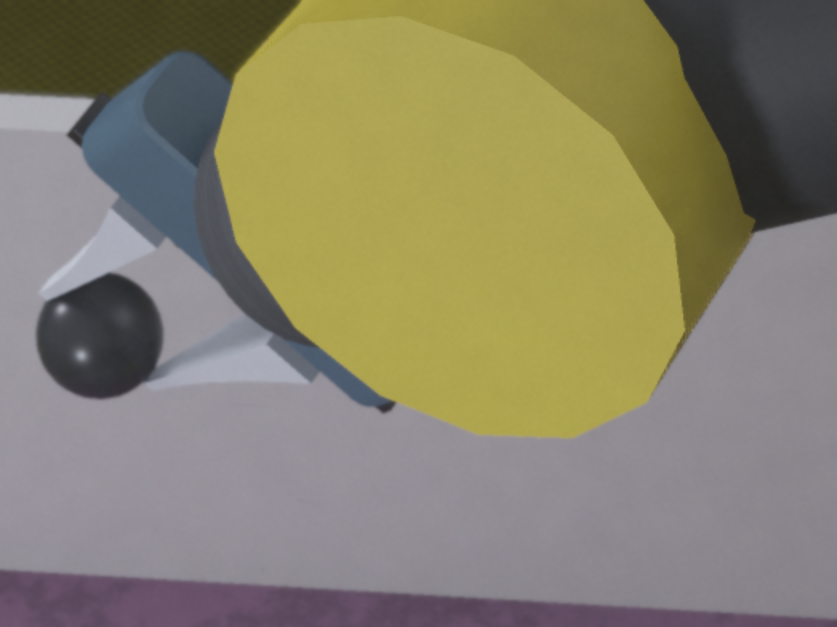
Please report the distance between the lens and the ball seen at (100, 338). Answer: about 792 mm
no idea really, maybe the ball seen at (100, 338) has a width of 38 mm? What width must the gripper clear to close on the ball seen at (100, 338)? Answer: about 39 mm
